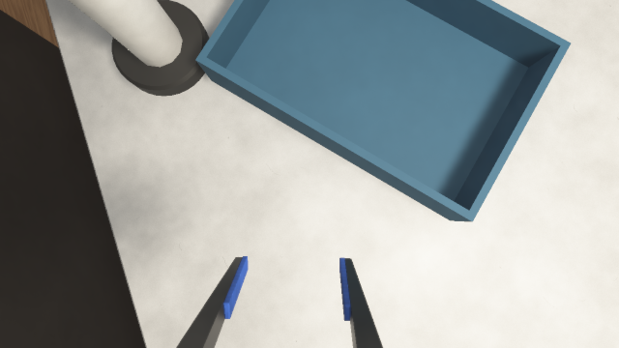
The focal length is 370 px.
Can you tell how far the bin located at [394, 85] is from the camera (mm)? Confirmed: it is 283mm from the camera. 283 mm.
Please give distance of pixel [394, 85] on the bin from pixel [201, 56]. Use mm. I get 140 mm.
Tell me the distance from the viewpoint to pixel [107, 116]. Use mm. 285 mm from the camera.
